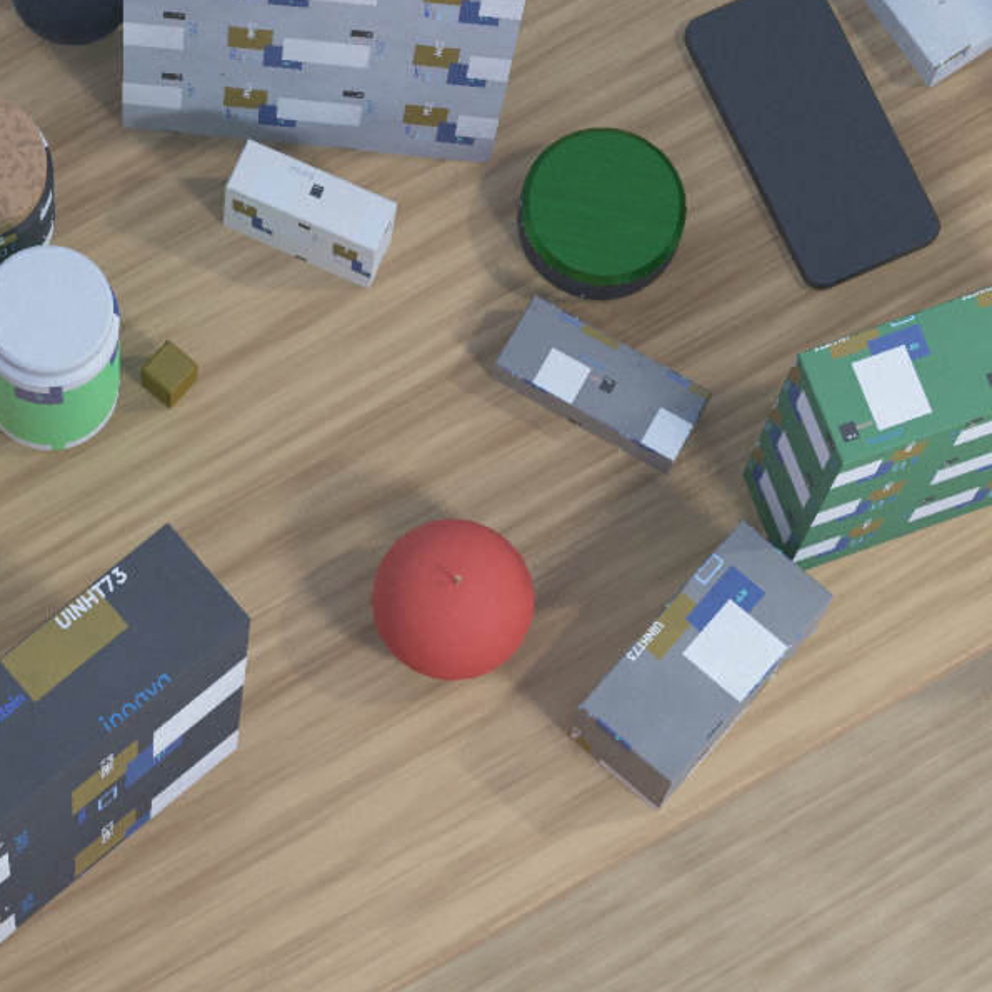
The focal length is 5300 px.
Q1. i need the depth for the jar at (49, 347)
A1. approx. 257 cm

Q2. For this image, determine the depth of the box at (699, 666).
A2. approx. 260 cm

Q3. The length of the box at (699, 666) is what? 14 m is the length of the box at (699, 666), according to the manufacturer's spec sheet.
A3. I think there's been a mix-up: it looks like 14 cm, not 14 m.

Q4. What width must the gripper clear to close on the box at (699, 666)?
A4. approx. 6 cm

